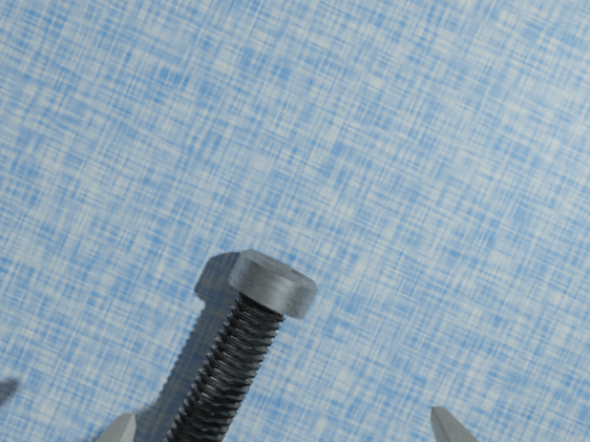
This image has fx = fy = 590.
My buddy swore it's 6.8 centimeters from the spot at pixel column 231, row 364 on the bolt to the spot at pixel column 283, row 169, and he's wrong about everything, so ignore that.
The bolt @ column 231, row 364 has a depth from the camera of 20.6 centimeters.
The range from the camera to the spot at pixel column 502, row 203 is 23.1 centimeters.
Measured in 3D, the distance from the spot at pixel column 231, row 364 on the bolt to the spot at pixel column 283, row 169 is 7.5 centimeters.
